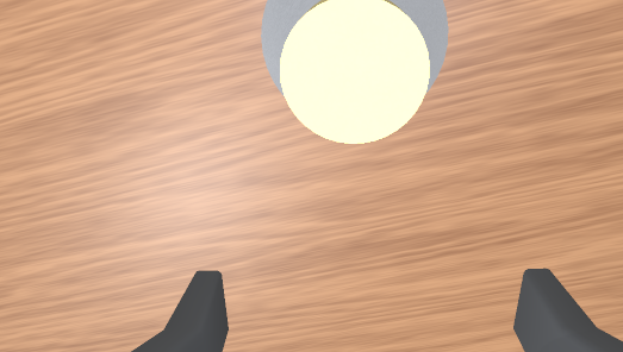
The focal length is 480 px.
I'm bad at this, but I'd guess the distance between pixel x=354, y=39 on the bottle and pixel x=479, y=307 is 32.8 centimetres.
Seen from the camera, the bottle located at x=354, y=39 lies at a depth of 9.2 centimetres.
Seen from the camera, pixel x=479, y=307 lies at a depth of 28.9 centimetres.
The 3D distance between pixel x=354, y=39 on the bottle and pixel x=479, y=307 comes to 24.3 centimetres.
